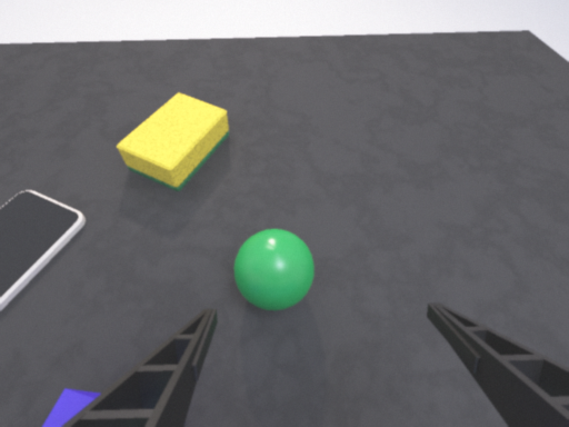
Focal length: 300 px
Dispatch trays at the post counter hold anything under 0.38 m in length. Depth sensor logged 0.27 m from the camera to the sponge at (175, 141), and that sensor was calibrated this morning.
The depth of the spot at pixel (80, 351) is 0.2 m.
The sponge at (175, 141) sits 0.27 m from the camera.
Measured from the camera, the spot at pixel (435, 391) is 0.201 m away.
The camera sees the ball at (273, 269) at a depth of 0.185 m.
